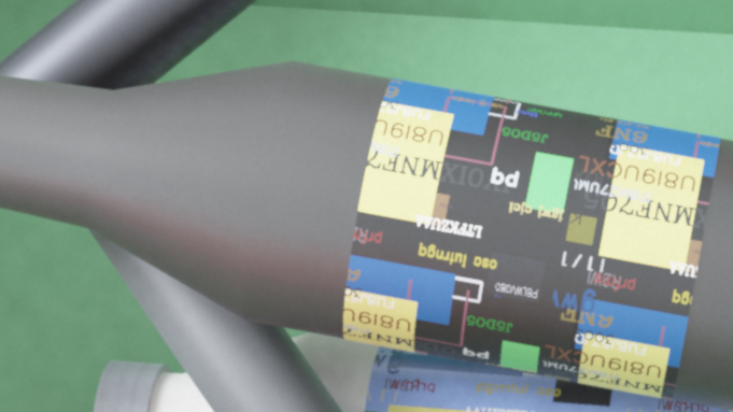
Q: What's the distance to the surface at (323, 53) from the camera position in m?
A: 1.023 metres.
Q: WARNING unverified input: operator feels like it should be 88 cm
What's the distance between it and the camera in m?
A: 1.023 metres.
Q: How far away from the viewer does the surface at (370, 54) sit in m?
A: 1.021 metres.
